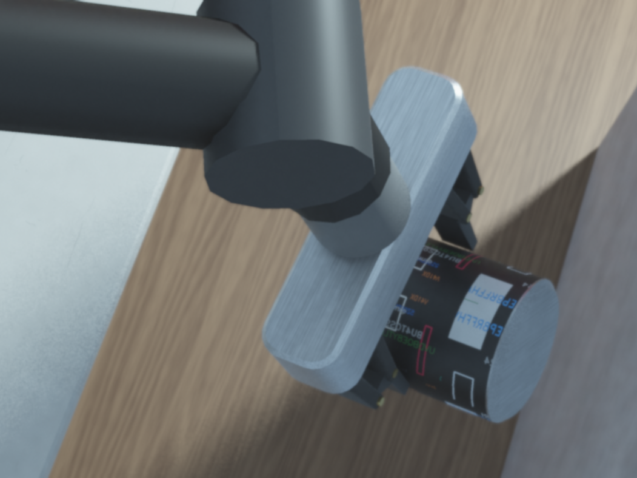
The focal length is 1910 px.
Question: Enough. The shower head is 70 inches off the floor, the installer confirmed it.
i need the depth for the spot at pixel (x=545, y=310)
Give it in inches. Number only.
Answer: 36.4

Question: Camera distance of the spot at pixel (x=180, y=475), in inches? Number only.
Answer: 67.1

